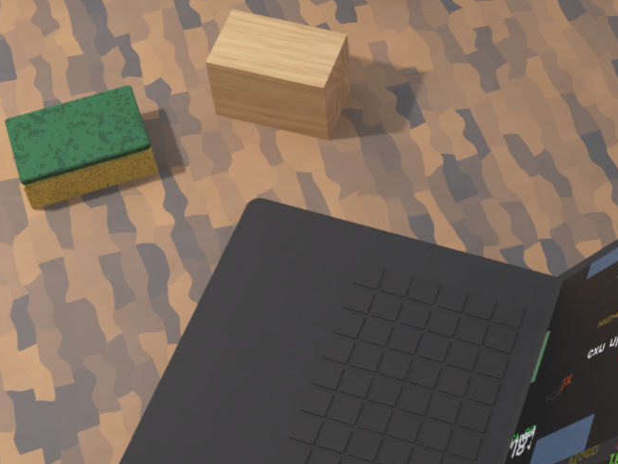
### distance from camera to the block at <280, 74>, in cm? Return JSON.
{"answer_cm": 97.3}

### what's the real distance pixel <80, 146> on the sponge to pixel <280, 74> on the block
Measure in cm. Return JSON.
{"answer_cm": 14.1}

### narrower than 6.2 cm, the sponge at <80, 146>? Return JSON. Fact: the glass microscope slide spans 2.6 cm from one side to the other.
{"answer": false}

